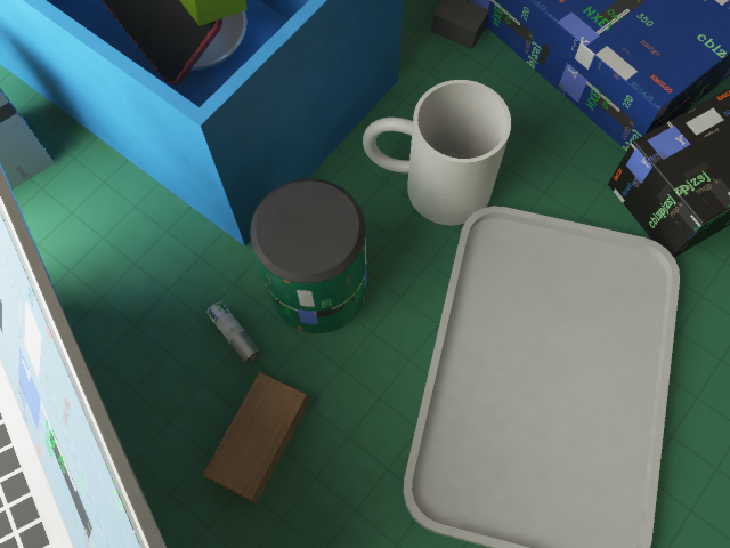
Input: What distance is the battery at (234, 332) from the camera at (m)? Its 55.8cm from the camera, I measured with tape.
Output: The depth is 0.558 metres.
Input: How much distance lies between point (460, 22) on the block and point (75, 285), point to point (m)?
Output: It comes to 0.385 metres.
